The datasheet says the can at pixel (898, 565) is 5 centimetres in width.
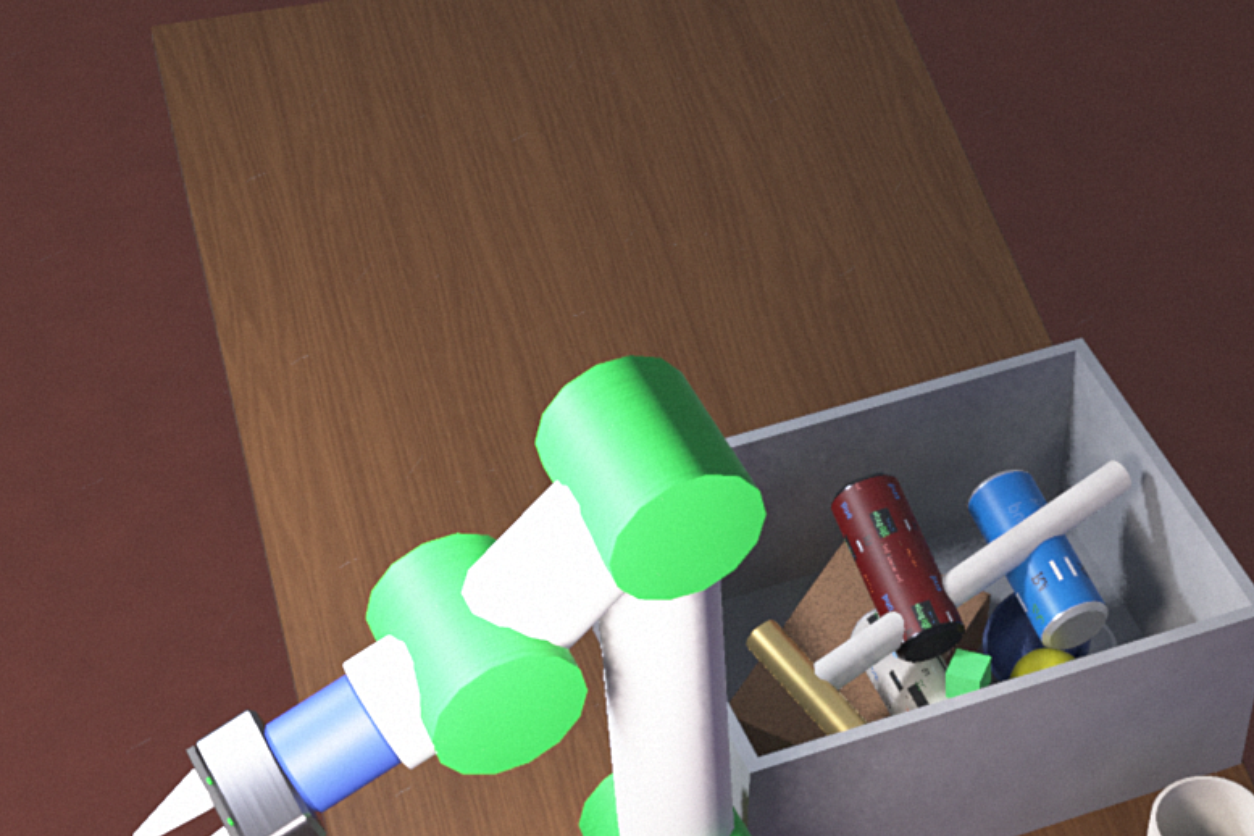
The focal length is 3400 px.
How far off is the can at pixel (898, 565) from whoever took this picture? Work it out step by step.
True size = 5.0 cm, as given
Edge pixels: (865, 582), (929, 552)
Size in pixels = sqrt((929 - 865)^2 + (582 - 552)^2) = 71 px
Depth = focal length * true size / size in pixels = 3400 * 5.0 / 71 = 239.4 cm
